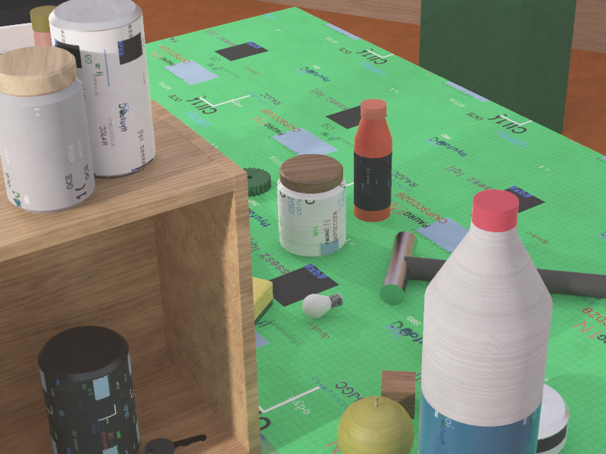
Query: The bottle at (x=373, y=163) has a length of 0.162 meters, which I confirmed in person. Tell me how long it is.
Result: 0.162 meters.
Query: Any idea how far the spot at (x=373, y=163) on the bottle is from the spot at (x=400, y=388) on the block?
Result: 0.389 meters.
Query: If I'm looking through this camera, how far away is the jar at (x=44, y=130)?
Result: 0.832 meters.
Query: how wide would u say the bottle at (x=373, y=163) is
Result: 0.048 meters.
